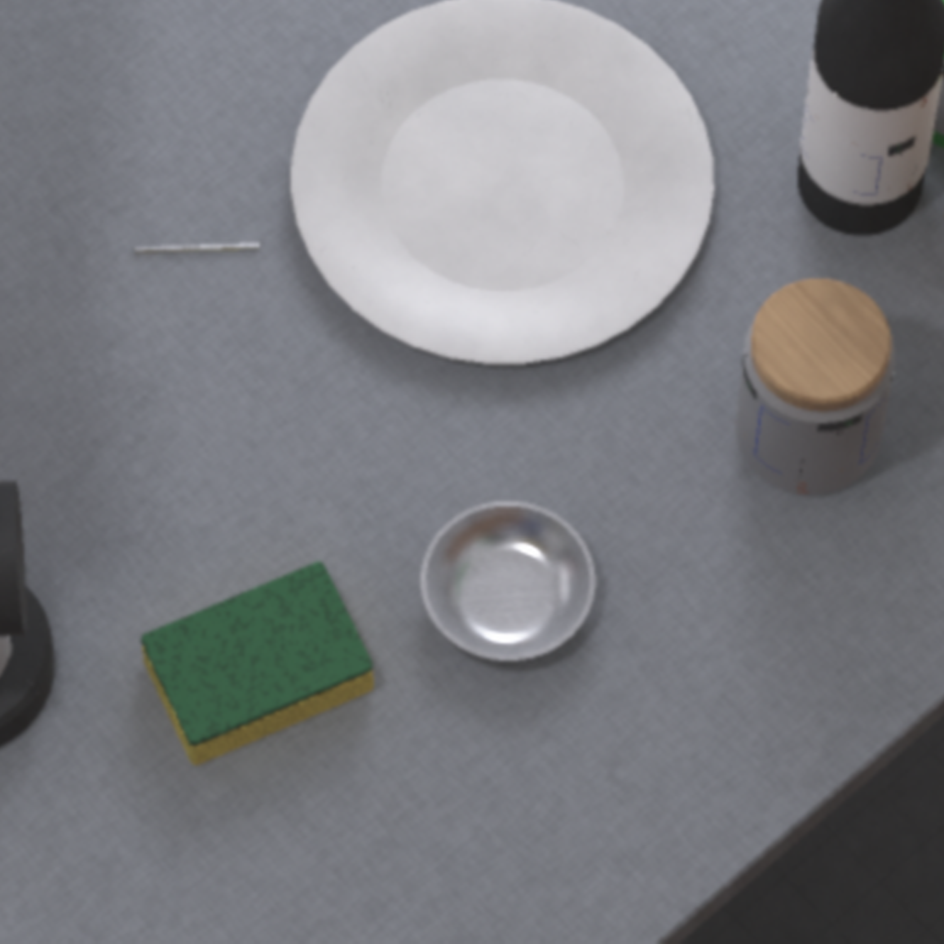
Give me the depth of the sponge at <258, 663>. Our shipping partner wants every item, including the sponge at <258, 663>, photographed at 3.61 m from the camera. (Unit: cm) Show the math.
Real size ≈ 11.4 cm
Edges: (163, 702), (350, 623)
Apparent size = √((350 - 163)² + (702 - 623)²) = 203 px
Focal length ≈ 5070 px
Distance from the camera = focal length · real size / apparent size = 5070 · 11.4 / 203 = 284.7 cm
